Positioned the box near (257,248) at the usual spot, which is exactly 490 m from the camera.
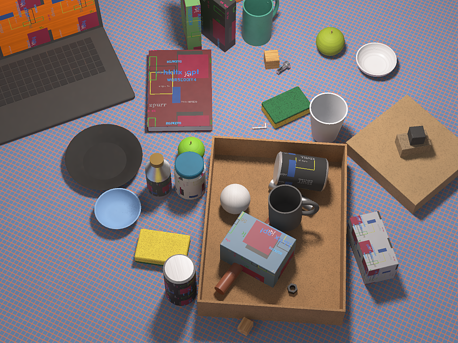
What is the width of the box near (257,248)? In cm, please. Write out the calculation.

490 m can't be right, so I'll go by the picture.
Distance from the camera ~ 207.1 cm
Edge pixels: (227, 232), (287, 265)
Apparent size = sqrt((287 - 227)**2 + (265 - 232)**2) = 68 px
Focal length ~ 980 px
Physical size = distance from the camera * apparent size / focal length = 207.1 * 68 / 980 = 14.4 cm
